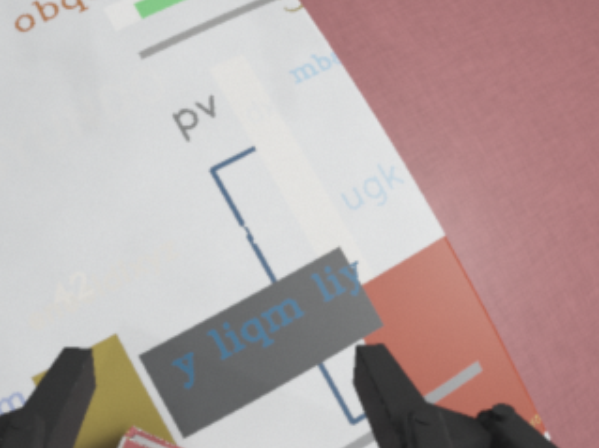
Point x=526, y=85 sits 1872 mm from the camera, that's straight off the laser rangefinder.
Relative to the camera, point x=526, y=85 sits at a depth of 1872 mm.
